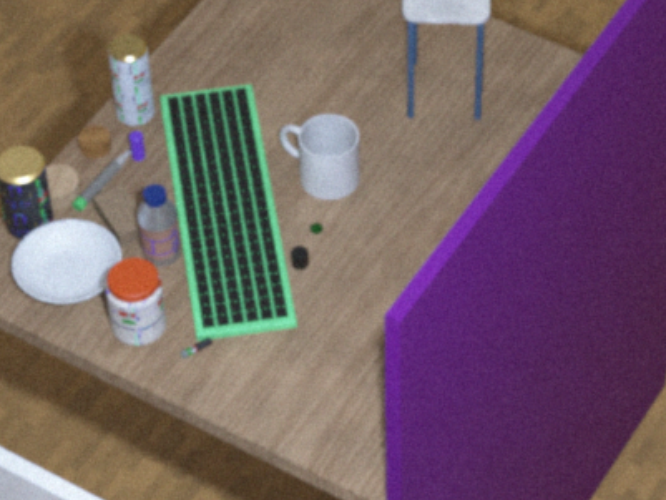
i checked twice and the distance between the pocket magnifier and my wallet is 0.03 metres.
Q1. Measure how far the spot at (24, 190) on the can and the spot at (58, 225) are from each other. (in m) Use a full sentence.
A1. Measured point to point, the spot at (24, 190) on the can and the spot at (58, 225) are 0.08 metres apart.

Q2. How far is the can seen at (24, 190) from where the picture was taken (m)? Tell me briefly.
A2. The can seen at (24, 190) sits 3.16 metres from the camera.

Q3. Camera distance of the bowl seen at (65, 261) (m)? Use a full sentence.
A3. Relative to the camera, the bowl seen at (65, 261) sits at a depth of 3.21 metres.

